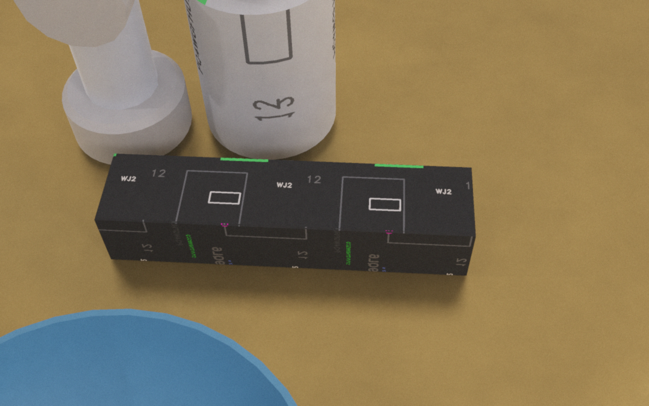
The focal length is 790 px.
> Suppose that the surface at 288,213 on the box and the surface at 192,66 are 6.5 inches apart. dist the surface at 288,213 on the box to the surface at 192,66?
6.5 inches.
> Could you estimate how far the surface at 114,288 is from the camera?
Approx. 16 inches.
